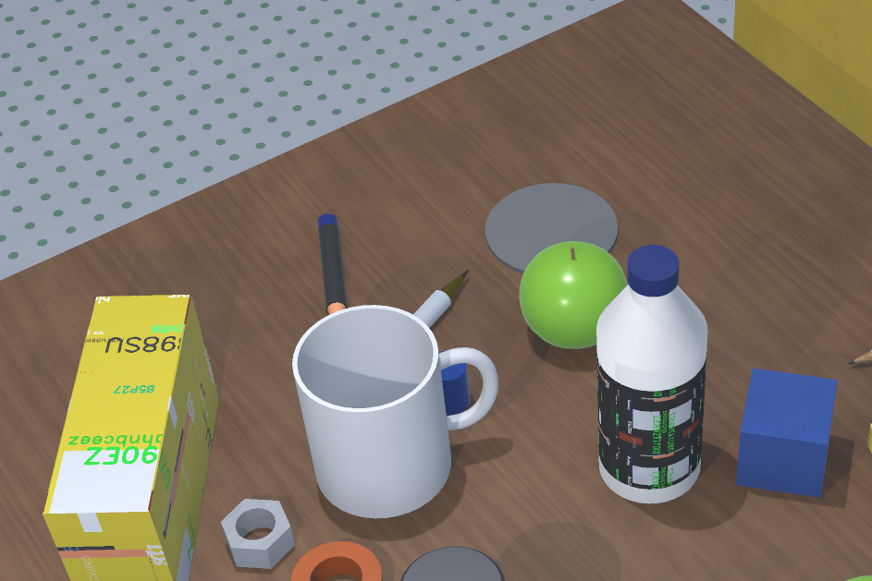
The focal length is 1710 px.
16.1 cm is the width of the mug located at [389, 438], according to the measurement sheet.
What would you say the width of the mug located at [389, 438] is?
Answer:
16.1 cm
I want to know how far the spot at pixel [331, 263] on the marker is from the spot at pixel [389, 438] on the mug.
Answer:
31.6 cm
